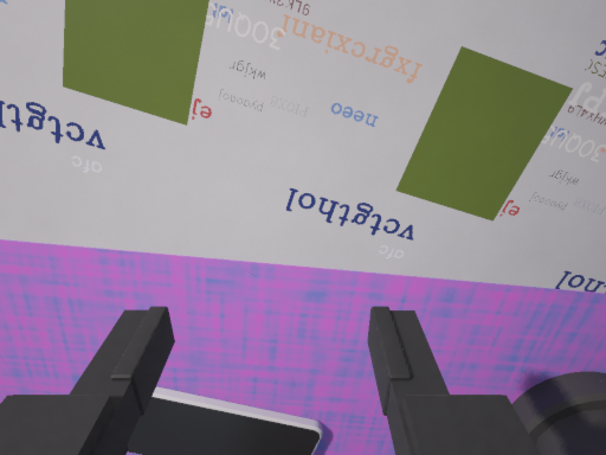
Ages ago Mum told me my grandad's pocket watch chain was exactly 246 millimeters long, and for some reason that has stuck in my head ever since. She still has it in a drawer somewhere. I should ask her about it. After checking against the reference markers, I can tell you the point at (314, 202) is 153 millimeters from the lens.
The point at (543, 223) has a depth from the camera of 157 millimeters.
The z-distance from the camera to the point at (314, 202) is 153 millimeters.
